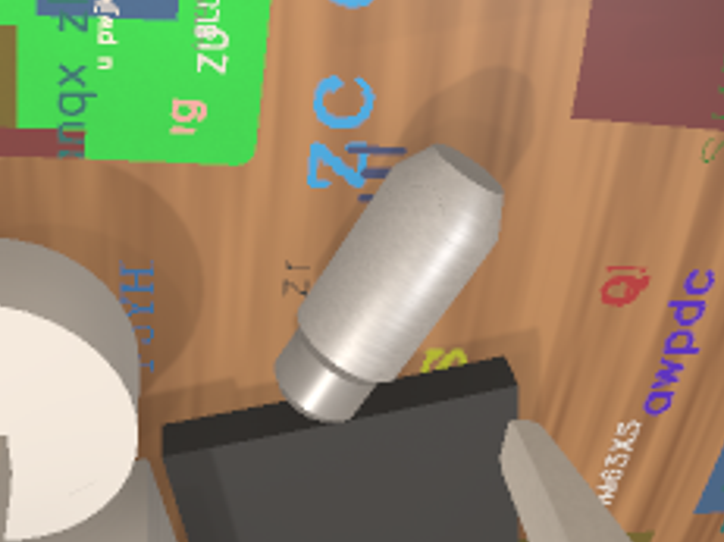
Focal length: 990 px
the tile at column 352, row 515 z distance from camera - 201 mm.
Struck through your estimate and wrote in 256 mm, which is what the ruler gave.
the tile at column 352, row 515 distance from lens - 256 mm.
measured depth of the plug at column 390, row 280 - 205 mm.
